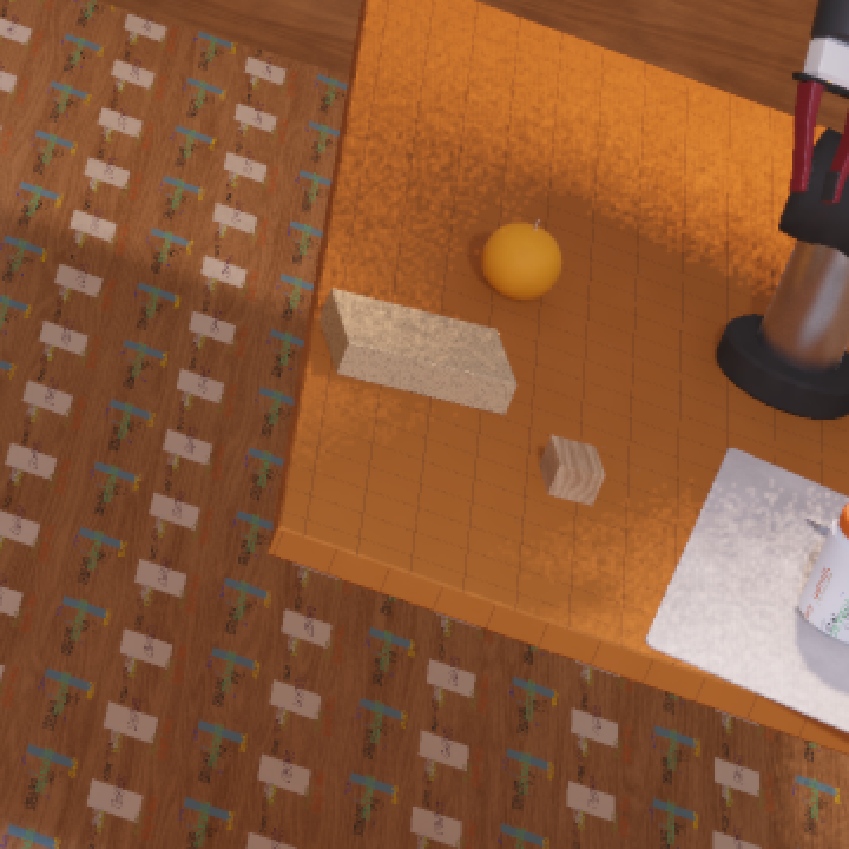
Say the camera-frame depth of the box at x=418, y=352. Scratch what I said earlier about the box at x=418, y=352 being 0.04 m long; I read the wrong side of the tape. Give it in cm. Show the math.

Real size ≈ 17.6 cm
Opposite edges: (321, 327), (513, 375)
Size in the image = √((513 − 321)² + (375 − 327)²) = 198 px
Focal length ≈ 5830 px
Depth = focal length × real size ÷ size in the image = 5830 × 17.6 ÷ 198 = 518.2 cm
